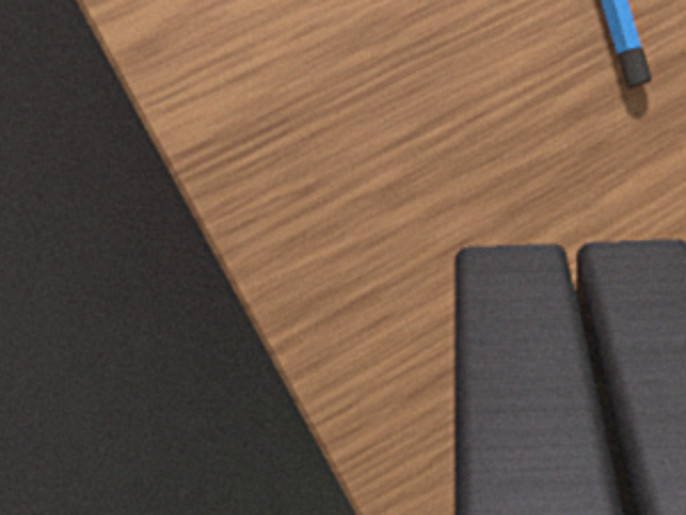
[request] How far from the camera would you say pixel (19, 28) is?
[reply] ~99.4 centimetres
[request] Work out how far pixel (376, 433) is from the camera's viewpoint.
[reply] ~32.3 centimetres
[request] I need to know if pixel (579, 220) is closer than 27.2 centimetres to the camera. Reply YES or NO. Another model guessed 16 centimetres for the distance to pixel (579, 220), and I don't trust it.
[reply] NO
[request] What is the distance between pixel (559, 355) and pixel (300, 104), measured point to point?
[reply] ~25.9 centimetres
